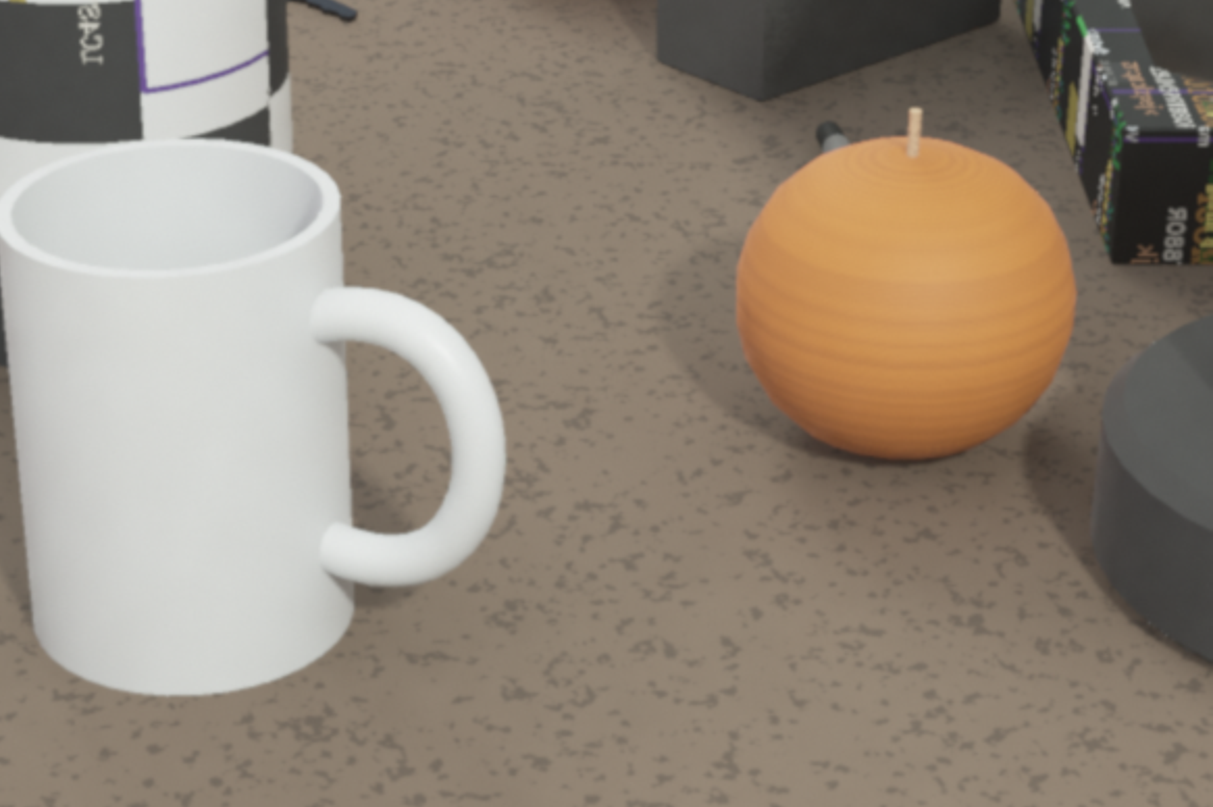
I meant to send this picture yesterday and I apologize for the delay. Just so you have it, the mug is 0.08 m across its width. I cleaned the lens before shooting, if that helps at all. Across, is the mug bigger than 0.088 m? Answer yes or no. no
